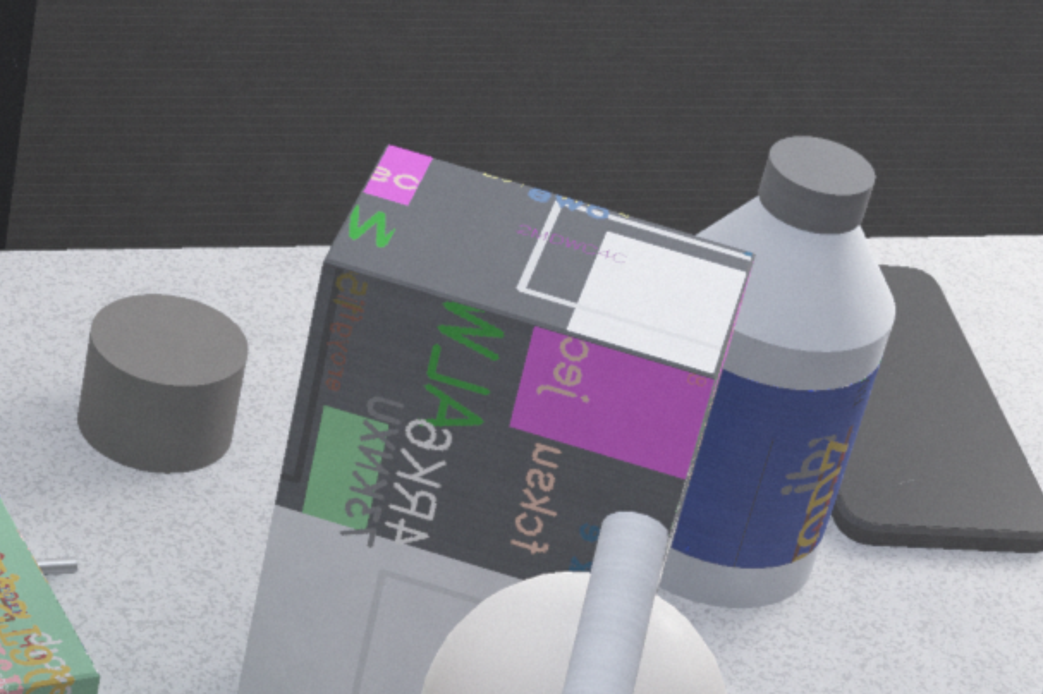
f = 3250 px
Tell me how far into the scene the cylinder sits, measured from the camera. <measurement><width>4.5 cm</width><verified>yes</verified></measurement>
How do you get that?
Real size = 4.5 cm (as stated)
Opposite edges: (85, 371), (239, 396)
Size in the image = √((239 - 85)² + (396 - 371)²) = 156 px
Distance from the camera = focal length · real size / size in the image = 3250 · 4.5 / 156 = 93.8 cm
